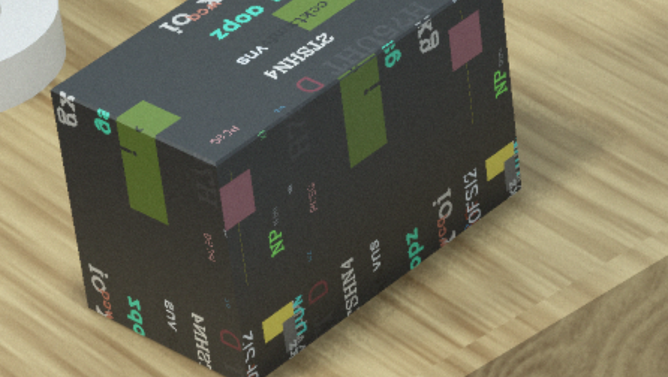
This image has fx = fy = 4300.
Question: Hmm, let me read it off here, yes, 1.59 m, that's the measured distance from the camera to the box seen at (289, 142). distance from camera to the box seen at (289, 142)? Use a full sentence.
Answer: Measured from the camera, the box seen at (289, 142) is 1.59 m away.

